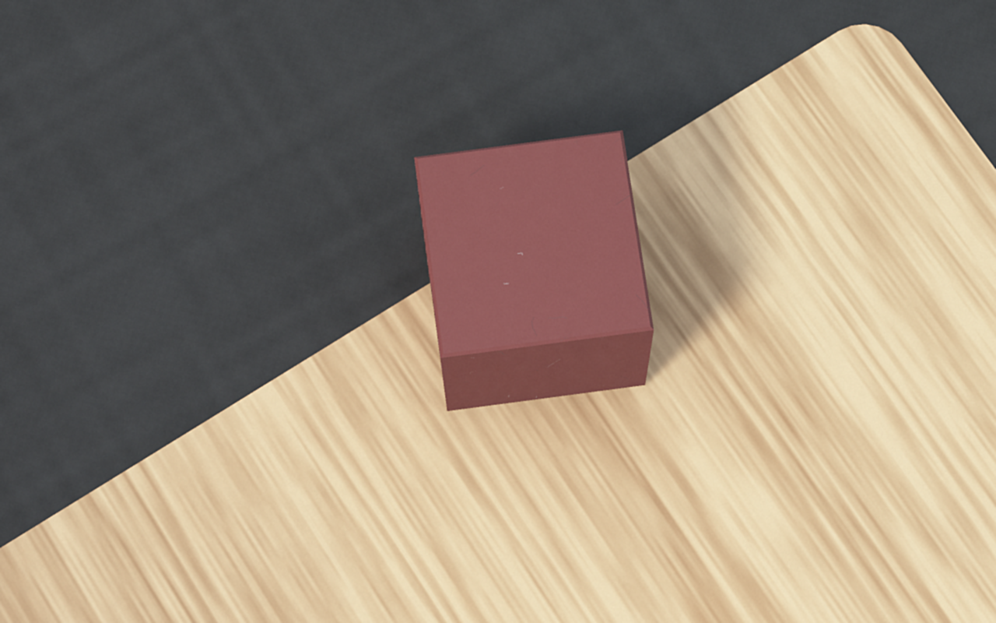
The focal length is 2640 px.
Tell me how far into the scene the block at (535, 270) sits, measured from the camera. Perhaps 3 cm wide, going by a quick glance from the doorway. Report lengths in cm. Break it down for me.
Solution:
Physical size ≈ 4.1 cm
Opposite edges: (430, 284), (642, 256)
Size in pixels = sqrt((642 - 430)^2 + (284 - 256)^2) = 214 px
Depth = focal length * physical size / size in pixels = 2640 * 4.1 / 214 = 50.6 cm
